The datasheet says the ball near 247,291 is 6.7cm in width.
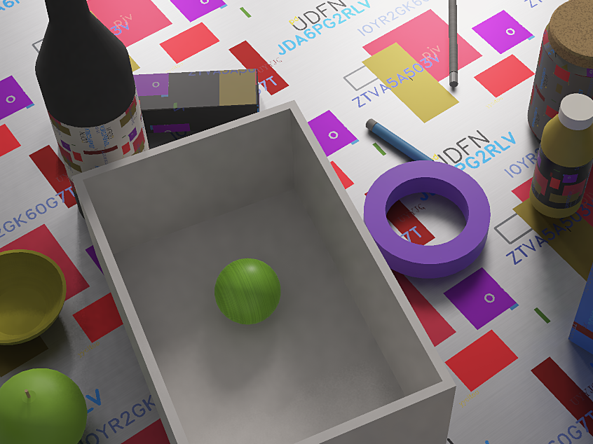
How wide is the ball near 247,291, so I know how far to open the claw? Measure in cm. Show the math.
True size ≈ 6.7 cm (given)
No estimate is needed, so the answer is 6.7 cm.
